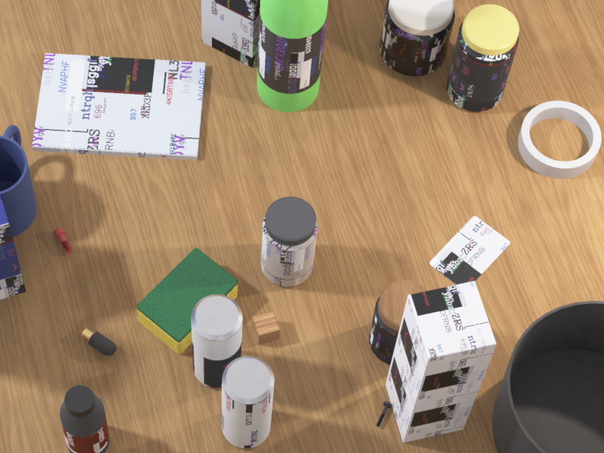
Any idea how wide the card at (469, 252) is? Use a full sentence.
The width of the card at (469, 252) is 0.05 m.
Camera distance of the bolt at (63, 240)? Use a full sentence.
Measured from the camera, the bolt at (63, 240) is 1.75 m away.
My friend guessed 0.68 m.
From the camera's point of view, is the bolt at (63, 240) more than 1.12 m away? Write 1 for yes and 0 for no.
1
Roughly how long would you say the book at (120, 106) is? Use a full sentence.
The longest visible dimension of the book at (120, 106) is 0.2 m.
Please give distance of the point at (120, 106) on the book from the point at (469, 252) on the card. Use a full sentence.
Taking depth into account, the point at (120, 106) on the book and the point at (469, 252) on the card are 0.45 m apart.
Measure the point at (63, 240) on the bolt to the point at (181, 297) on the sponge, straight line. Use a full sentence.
Going straight from the point at (63, 240) on the bolt to the point at (181, 297) on the sponge covers 0.17 m.
